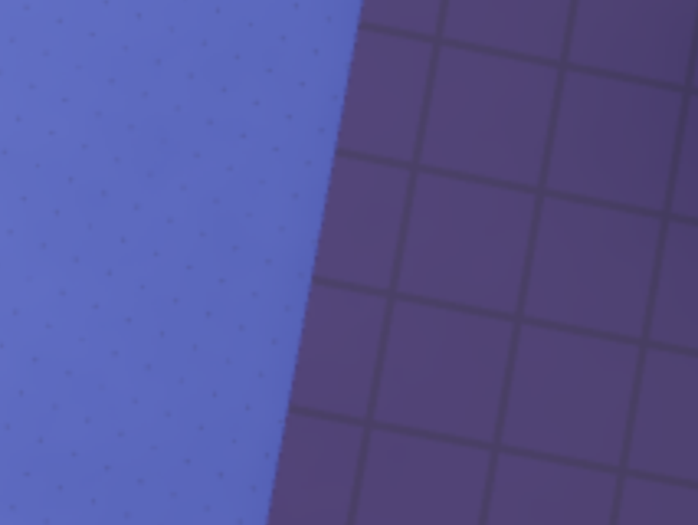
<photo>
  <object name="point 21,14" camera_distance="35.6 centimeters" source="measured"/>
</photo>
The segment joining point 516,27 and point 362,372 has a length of 8.4 centimeters.
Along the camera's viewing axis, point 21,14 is 35.6 centimeters out.
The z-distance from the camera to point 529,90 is 37.4 centimeters.
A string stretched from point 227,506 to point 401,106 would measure 9.6 centimeters.
